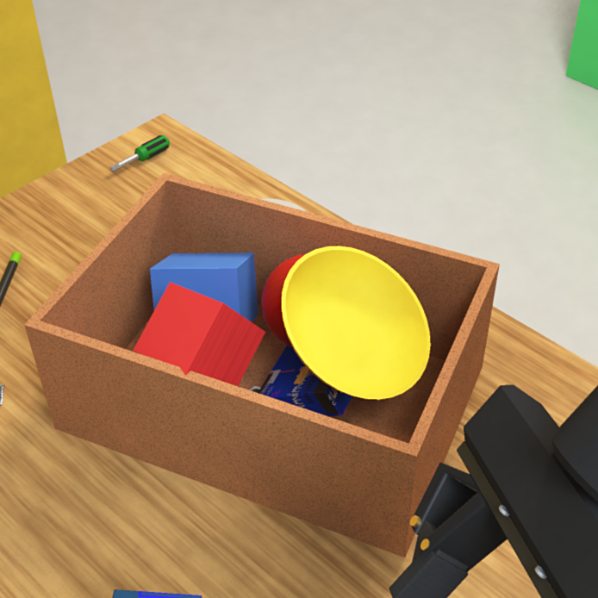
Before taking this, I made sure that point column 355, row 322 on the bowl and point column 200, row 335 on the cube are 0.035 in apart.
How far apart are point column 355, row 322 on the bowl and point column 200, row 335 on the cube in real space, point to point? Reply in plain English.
That 0.035 in doesn't fit this picture. I'd estimate 4.9 in.
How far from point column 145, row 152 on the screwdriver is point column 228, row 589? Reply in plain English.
They're about 20.6 in apart.
